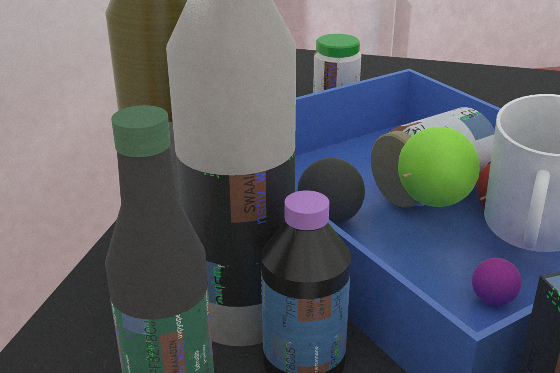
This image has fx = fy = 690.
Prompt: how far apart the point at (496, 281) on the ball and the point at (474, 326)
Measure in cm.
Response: 4.1 centimeters

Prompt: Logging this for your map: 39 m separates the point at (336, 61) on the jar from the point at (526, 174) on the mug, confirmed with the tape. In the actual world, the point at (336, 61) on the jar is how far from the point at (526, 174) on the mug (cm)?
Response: That 39 m doesn't fit this picture. I'd estimate 38.9 centimeters.

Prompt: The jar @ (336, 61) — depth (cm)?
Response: 89.3 centimeters

